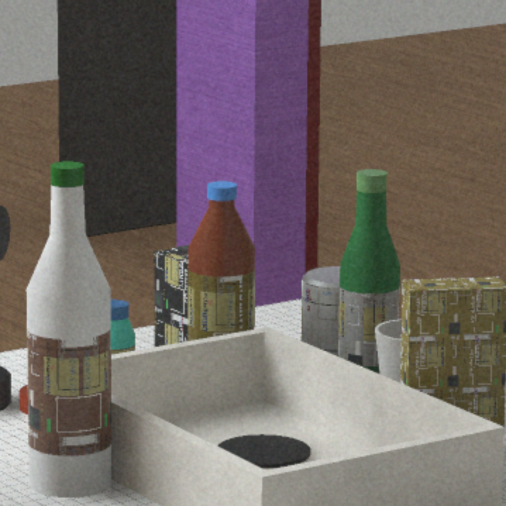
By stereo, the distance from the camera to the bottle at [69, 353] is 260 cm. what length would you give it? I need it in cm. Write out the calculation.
Distance ~ 260.0 cm (as stated)
Edge pixels: (69, 162), (69, 496)
Apparent span = 496 - 162 = 334 px
Focal length ~ 2940 px
True span = distance * apparent span / focal length = 260.0 * 334 / 2940 = 29.5 cm
